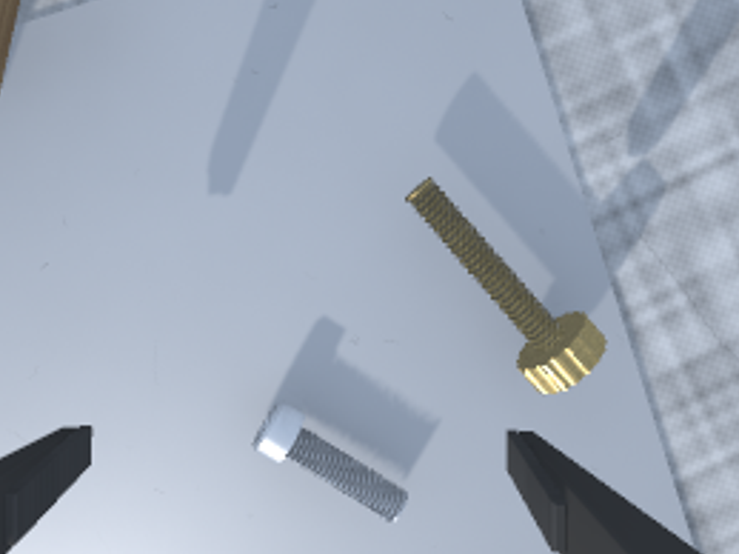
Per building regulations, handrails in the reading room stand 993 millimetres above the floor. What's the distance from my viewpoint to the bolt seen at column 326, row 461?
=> 171 millimetres
